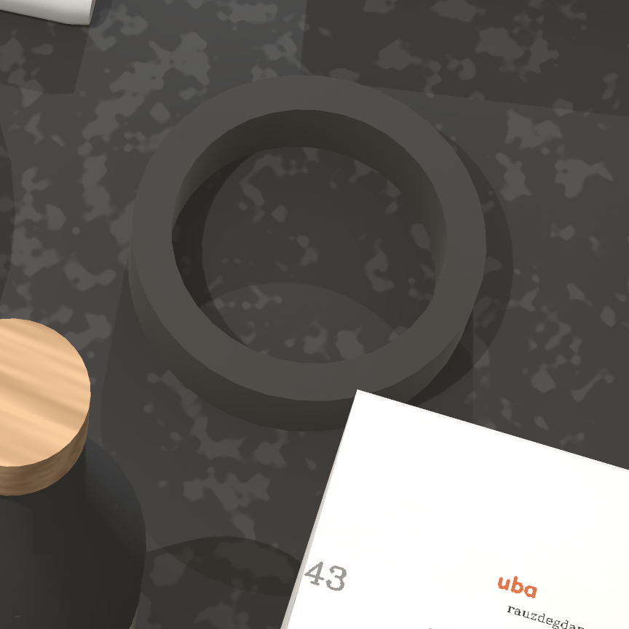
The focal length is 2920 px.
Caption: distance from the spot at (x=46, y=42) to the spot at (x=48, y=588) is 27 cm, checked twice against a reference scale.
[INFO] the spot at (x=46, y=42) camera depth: 84.1 cm
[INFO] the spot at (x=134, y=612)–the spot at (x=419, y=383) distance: 16.9 cm
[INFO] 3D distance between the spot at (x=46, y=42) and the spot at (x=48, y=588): 27 cm
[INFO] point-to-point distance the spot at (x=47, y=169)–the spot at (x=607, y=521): 37.5 cm
